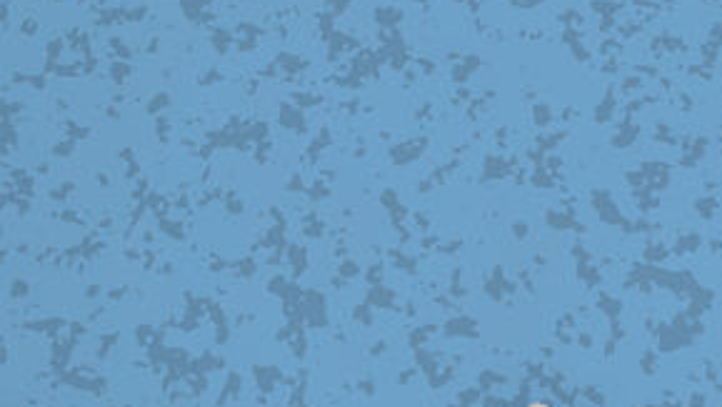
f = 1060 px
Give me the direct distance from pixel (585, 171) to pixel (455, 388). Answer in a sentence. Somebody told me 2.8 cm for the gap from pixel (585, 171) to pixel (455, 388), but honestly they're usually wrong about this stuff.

Pixel (585, 171) and pixel (455, 388) are 6.1 cm apart.

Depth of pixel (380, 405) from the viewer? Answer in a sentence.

The distance from the camera to pixel (380, 405) is 24.1 cm.

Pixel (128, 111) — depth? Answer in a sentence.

The range from the camera to pixel (128, 111) is 26.5 cm.

